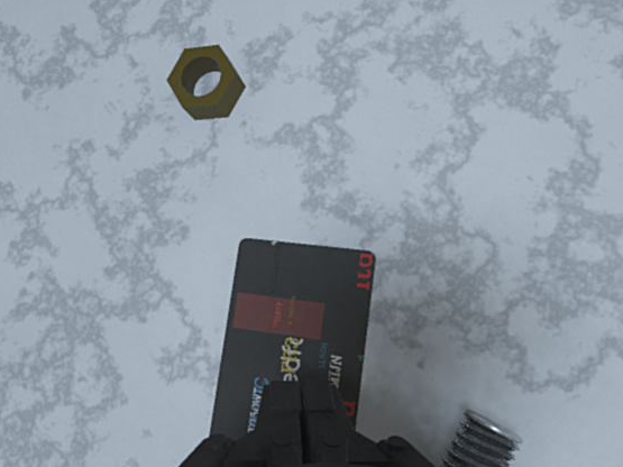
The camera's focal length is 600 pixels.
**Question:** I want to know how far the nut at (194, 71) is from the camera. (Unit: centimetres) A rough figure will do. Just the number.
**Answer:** 25

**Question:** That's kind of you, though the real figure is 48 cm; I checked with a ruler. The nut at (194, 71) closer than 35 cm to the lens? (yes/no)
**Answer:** no

